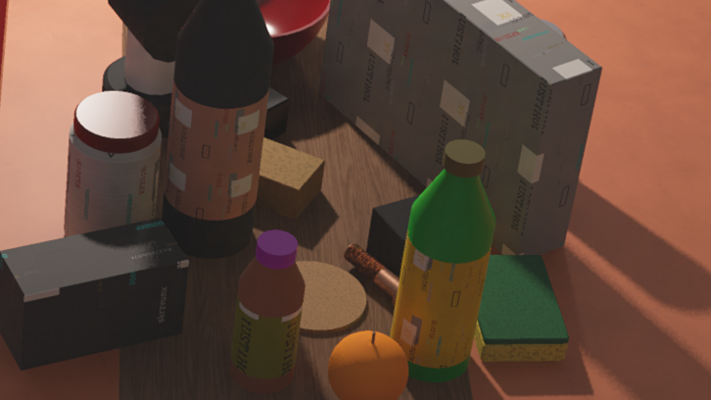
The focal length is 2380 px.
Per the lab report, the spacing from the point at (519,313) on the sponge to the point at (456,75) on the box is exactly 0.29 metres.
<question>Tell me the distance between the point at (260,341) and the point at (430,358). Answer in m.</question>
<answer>0.19 metres</answer>
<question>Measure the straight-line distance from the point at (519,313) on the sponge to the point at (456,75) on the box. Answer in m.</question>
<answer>0.29 metres</answer>
